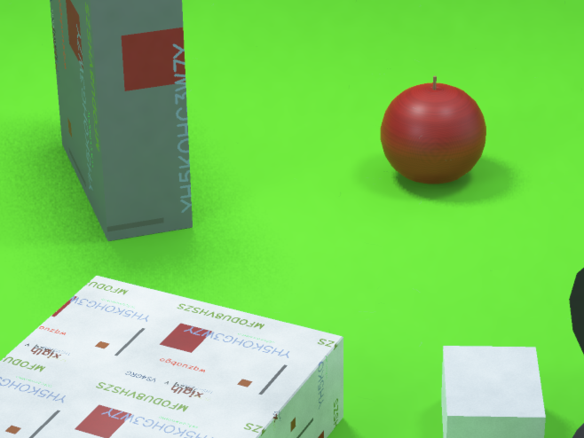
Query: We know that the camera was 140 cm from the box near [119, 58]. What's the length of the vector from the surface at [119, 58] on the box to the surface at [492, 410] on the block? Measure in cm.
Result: About 43.1 cm.
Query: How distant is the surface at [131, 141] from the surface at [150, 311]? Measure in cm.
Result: About 23.2 cm.
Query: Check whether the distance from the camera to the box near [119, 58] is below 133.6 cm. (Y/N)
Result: N.
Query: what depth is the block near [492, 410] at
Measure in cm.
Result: About 117.6 cm.
